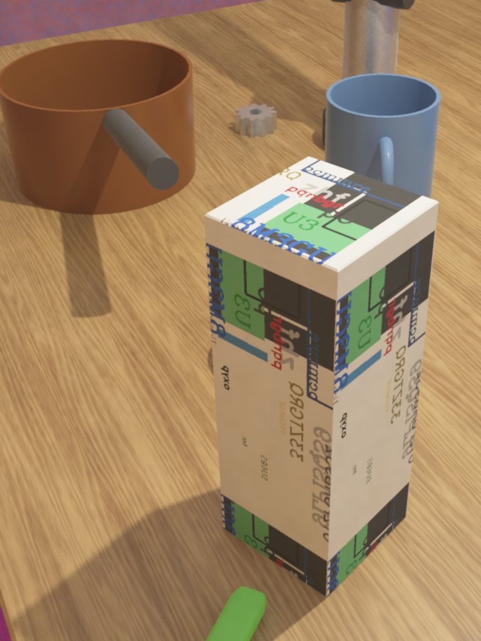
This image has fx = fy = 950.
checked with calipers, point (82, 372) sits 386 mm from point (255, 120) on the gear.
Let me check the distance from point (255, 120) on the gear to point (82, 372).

386 mm.

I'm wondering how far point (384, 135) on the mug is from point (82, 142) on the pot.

245 mm.

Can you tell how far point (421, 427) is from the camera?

581 mm.

